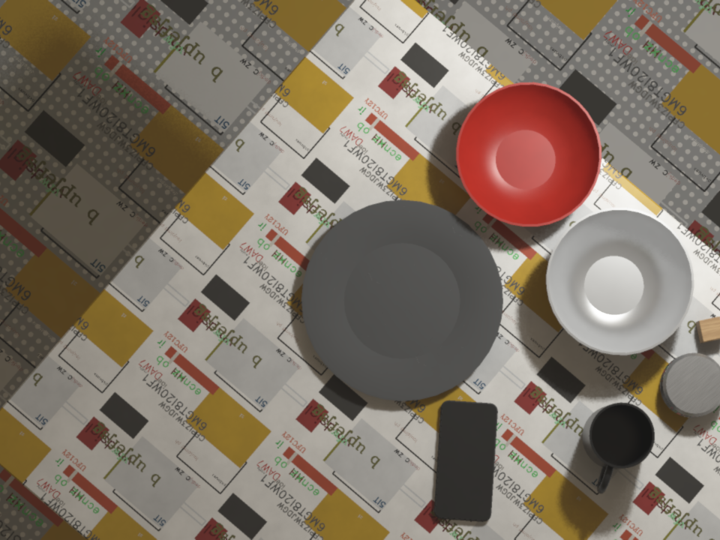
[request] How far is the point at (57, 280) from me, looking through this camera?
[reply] 4.25 metres
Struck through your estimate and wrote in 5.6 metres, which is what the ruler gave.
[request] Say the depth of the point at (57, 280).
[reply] 5.6 metres
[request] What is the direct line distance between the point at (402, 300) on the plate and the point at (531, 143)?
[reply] 0.36 metres
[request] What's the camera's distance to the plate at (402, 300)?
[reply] 4.68 metres
